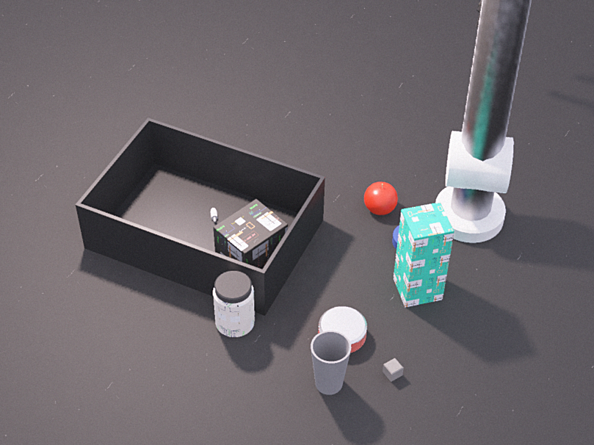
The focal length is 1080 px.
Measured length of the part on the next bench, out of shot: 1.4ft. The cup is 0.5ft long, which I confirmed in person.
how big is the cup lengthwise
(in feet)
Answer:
0.5ft.
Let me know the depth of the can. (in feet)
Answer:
The camera is 8.4ft from the can.
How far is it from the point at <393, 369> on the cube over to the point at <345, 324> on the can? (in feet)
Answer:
0.5ft
